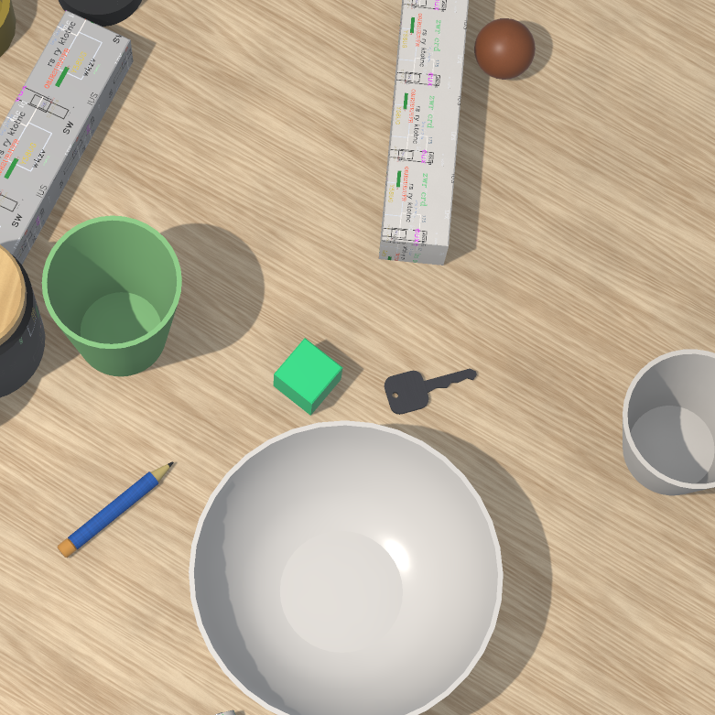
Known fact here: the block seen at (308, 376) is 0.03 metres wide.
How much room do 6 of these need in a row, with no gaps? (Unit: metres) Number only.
0.18
